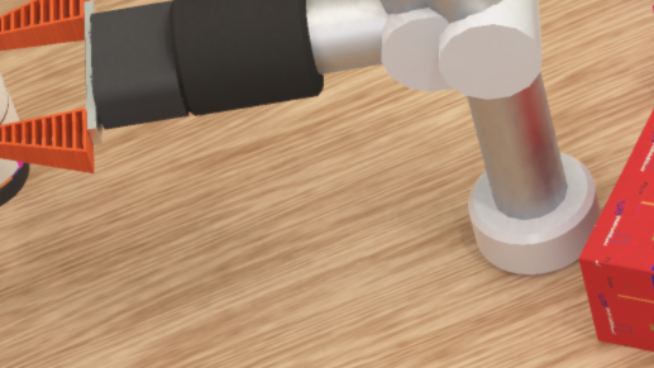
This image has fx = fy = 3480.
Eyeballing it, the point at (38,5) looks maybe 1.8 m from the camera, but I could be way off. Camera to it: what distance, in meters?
2.08 m

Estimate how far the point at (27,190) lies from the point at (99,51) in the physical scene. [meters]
0.25 m

